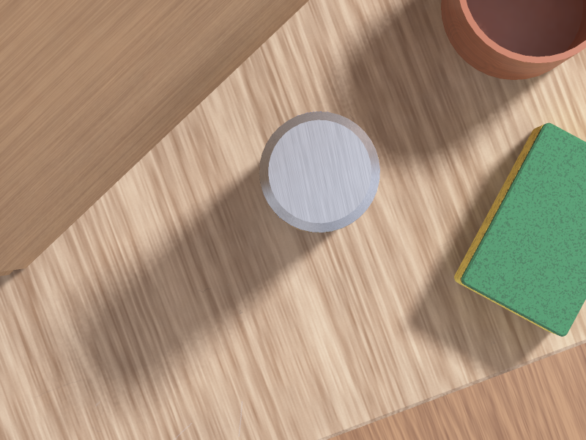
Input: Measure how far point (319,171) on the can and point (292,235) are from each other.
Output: 13.7 centimetres
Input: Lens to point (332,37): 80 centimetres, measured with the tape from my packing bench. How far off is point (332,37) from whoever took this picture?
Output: 80 centimetres
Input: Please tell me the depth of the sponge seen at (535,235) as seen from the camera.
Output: 76 centimetres
